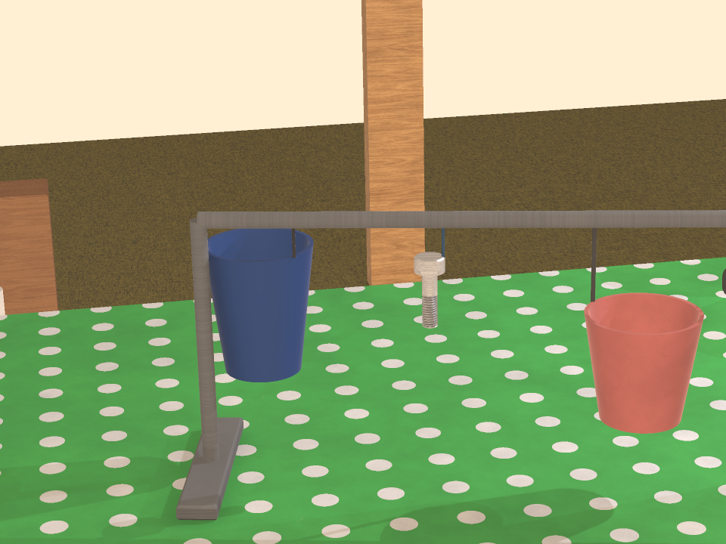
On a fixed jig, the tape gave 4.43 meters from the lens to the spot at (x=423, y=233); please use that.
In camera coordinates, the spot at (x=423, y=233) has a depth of 4.43 meters.
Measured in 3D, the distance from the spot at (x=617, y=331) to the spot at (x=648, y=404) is 0.06 meters.
